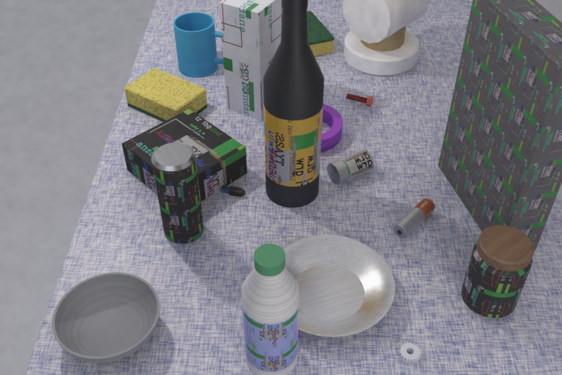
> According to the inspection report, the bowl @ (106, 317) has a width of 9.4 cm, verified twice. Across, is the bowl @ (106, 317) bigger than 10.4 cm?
No.
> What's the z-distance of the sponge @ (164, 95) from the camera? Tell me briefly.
83.2 cm.
